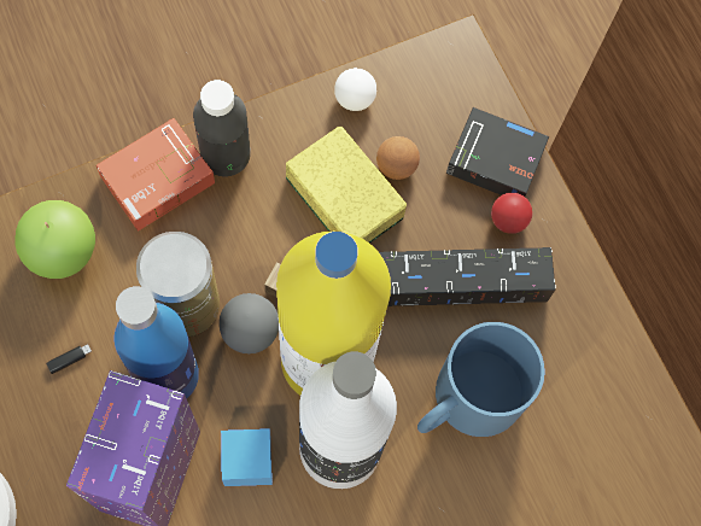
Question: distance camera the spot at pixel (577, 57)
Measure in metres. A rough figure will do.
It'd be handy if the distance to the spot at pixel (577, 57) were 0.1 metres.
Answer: Around 2.04 metres.

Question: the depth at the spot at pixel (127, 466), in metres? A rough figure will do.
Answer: 0.92 metres.

